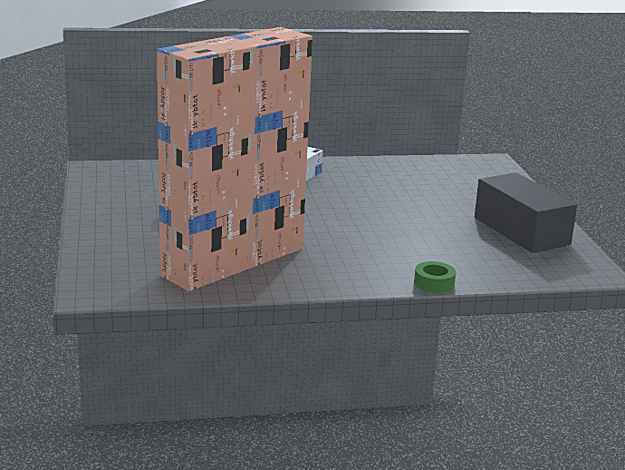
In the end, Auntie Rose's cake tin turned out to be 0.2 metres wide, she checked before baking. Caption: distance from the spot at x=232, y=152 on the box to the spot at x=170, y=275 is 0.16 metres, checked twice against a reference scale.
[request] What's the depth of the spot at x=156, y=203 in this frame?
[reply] About 1.45 metres.
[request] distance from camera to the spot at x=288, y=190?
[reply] About 1.28 metres.
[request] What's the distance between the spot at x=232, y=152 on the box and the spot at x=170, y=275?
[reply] 0.16 metres.
